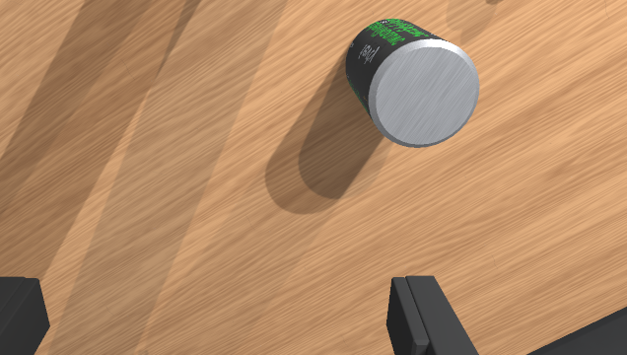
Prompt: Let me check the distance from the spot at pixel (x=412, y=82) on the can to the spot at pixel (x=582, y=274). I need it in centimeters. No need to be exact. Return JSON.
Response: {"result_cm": 35}

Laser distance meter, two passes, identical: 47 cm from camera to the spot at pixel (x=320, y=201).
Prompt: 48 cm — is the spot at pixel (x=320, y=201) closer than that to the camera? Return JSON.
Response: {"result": true}

